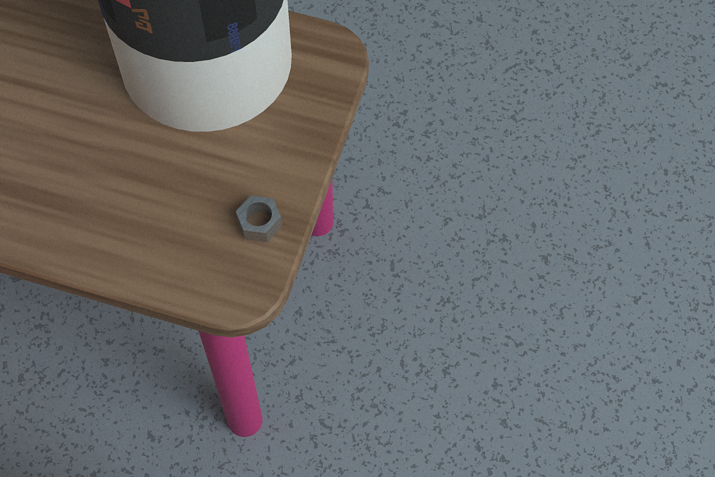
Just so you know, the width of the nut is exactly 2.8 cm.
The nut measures 2.8 cm across.
